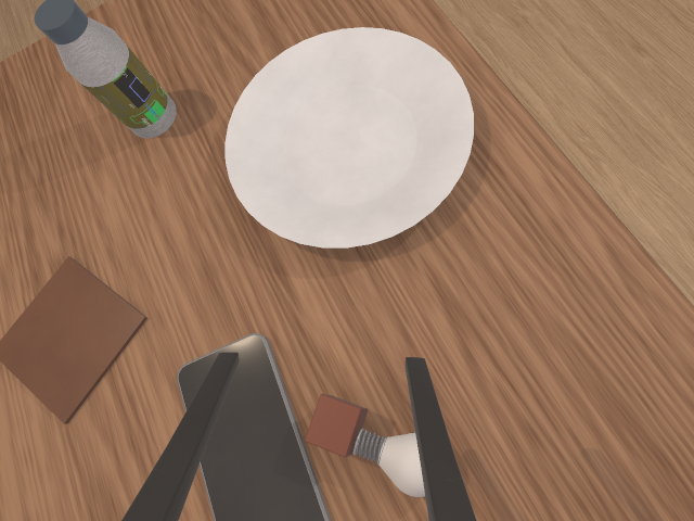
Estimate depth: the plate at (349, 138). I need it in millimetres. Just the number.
373
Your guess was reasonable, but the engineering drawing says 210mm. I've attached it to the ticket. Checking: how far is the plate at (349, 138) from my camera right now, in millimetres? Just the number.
210
